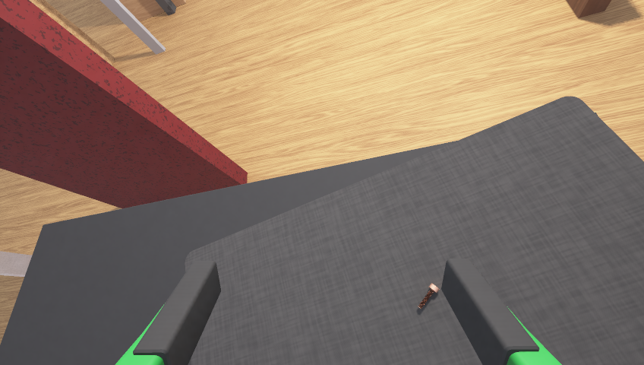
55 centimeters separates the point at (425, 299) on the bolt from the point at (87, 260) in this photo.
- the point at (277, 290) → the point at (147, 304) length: 21 centimeters
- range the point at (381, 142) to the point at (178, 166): 99 centimeters
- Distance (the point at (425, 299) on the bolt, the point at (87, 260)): 55 centimeters
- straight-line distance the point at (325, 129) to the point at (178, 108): 118 centimeters
